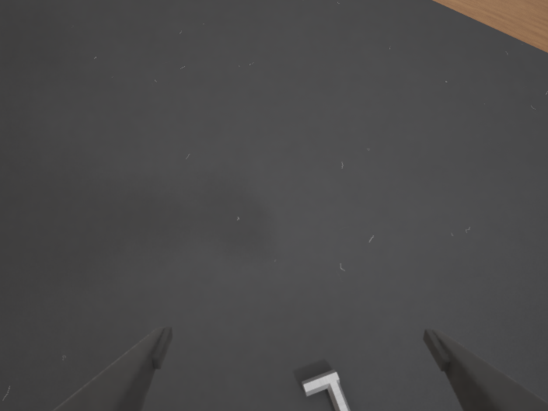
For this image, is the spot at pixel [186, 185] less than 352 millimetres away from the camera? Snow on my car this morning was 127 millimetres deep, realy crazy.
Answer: Yes
